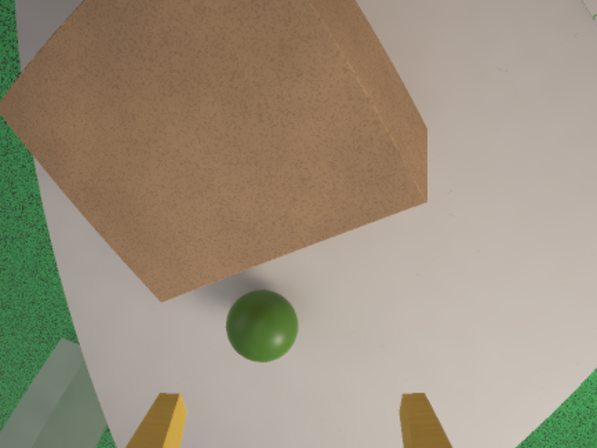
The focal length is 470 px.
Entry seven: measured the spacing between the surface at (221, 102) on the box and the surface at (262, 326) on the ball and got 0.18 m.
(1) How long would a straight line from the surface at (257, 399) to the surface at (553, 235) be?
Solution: 0.332 m
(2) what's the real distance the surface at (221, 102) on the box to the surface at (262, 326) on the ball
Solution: 0.18 m
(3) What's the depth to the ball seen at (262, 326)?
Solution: 0.32 m
